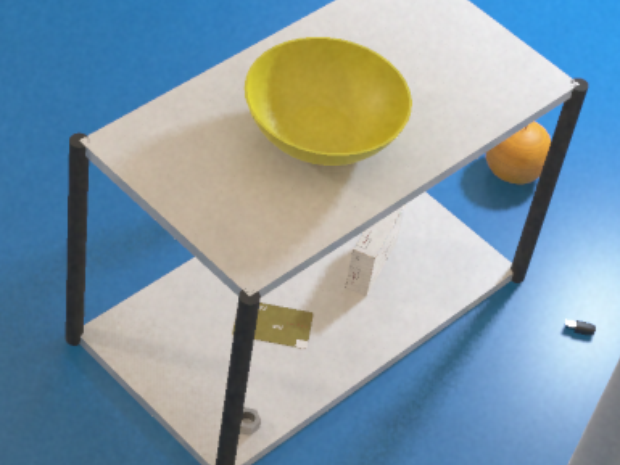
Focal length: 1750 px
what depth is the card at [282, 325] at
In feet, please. 6.5 ft
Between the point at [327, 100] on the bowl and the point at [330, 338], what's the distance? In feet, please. 1 ft
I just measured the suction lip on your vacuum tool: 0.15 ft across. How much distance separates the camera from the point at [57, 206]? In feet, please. 6.8 ft
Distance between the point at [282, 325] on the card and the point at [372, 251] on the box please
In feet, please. 0.4 ft
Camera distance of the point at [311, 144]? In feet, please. 5.7 ft
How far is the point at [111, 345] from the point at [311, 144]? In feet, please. 1.2 ft
